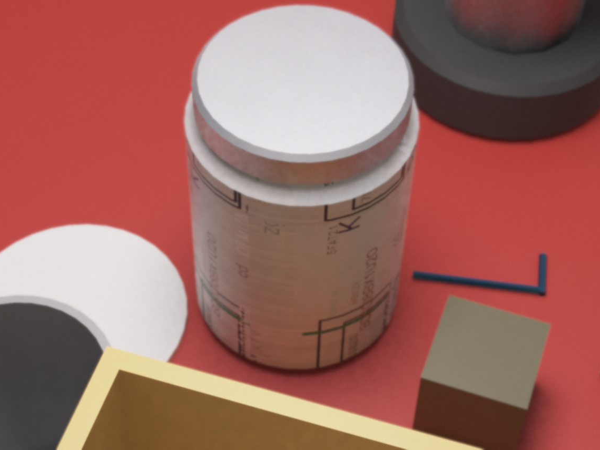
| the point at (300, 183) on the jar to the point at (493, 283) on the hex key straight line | 0.143 m |
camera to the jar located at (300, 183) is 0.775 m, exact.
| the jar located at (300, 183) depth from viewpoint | 0.775 m |
